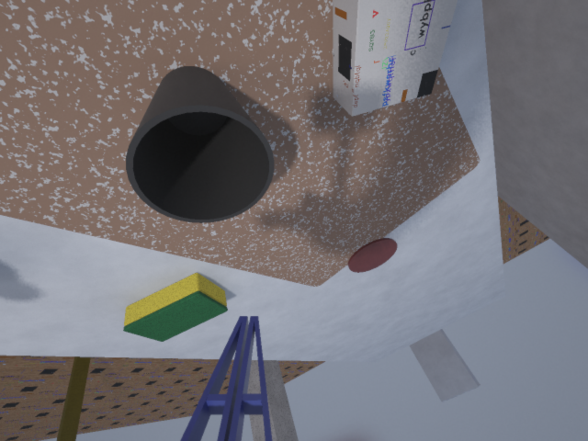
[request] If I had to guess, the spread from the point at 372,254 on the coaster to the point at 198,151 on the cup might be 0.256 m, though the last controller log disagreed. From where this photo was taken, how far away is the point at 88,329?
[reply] around 0.371 m
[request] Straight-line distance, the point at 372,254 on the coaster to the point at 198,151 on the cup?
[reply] around 0.354 m
